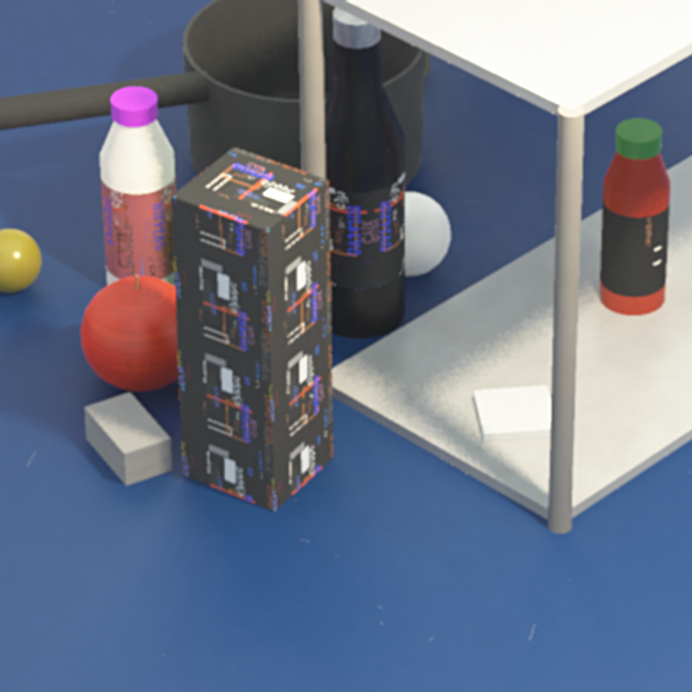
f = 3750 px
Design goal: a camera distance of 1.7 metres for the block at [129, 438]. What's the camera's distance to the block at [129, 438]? 2.35 metres
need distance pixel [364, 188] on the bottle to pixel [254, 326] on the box 0.19 metres
